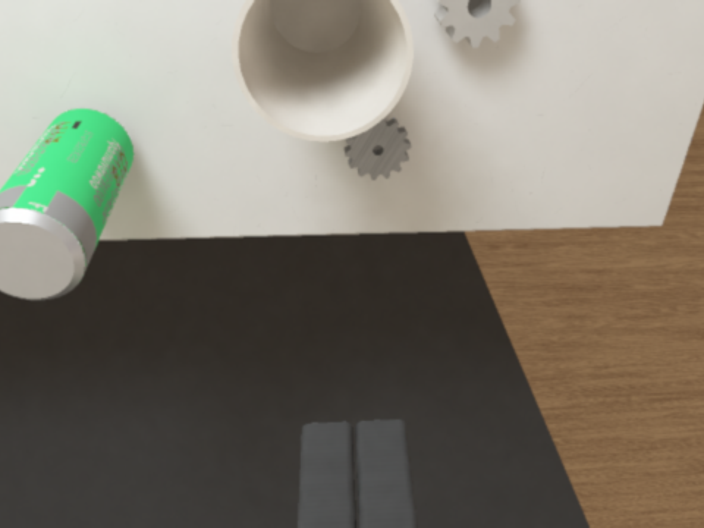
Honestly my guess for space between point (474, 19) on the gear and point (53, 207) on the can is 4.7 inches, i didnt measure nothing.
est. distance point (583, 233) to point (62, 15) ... 44.7 inches
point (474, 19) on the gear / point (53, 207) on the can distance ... 9.9 inches
